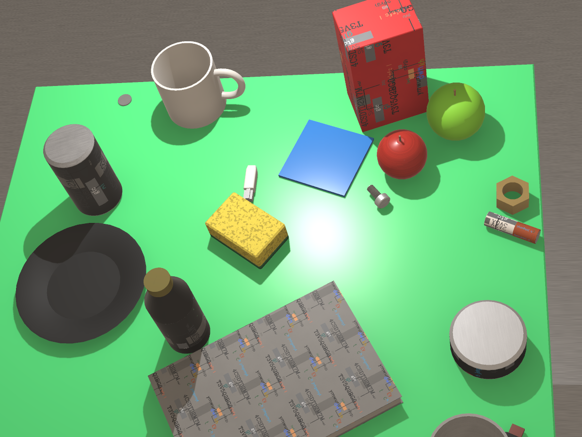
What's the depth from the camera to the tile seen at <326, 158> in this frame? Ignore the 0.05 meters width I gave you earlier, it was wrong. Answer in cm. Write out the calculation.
Real size: about 9.5 cm
Edges: (293, 147), (359, 167)
Size in pixels = sqrt((359 - 293)^2 + (167 - 147)^2) = 69 px
Focal length: about 1000 px
Depth = focal length * real size / size in pixels = 1000 * 9.5 / 69 = 137.7 cm
